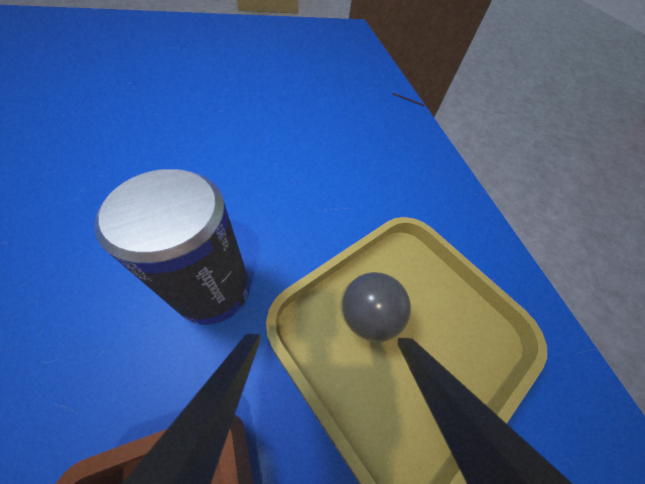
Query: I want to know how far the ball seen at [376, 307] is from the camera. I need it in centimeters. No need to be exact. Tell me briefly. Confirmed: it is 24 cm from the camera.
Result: From what you told me, 24 cm.
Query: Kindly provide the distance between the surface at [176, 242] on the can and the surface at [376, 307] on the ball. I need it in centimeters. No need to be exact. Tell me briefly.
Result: 17 cm
